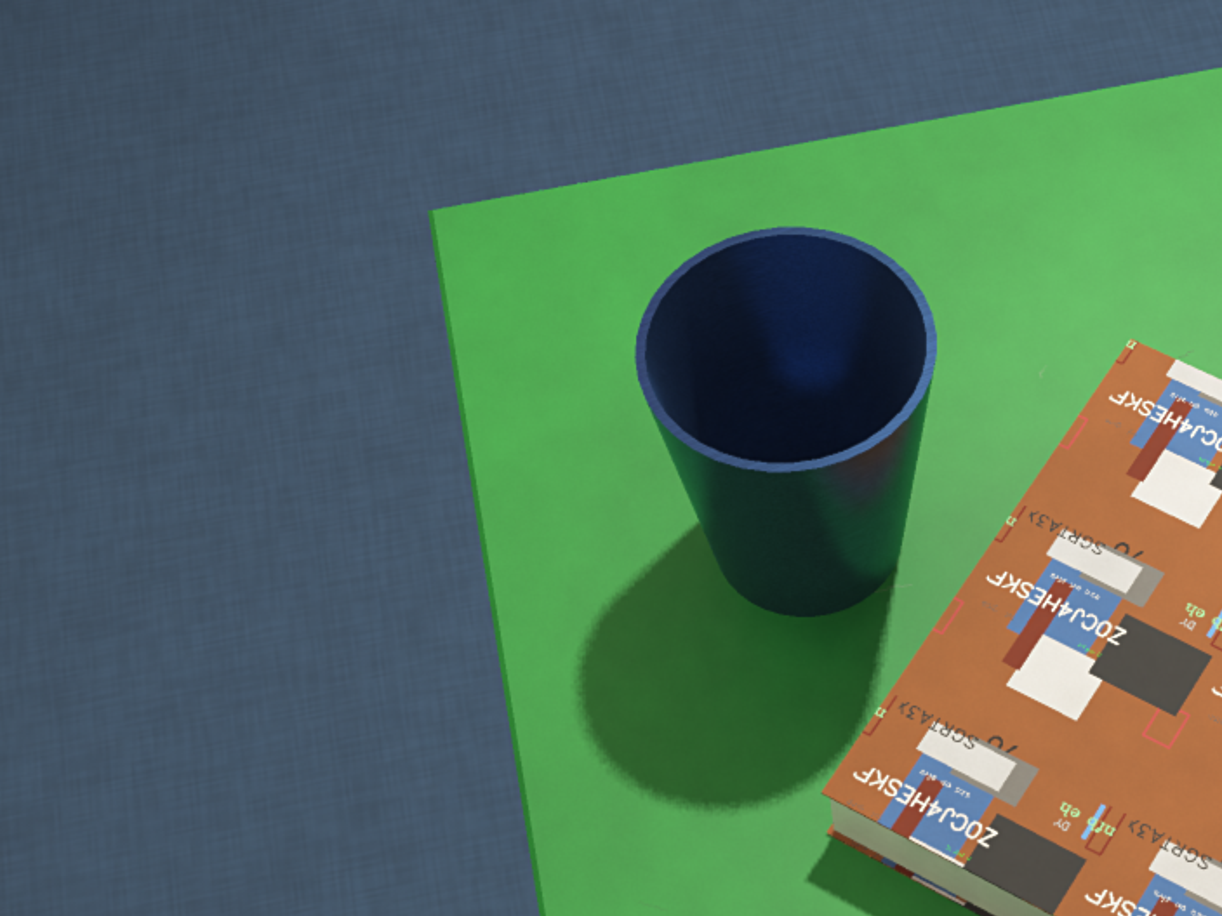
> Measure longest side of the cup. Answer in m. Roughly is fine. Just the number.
0.12
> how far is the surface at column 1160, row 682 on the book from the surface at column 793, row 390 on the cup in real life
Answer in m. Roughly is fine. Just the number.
0.16
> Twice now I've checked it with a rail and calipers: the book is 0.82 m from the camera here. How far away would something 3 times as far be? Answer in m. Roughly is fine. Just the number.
2.46
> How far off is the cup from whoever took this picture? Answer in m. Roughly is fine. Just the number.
0.87
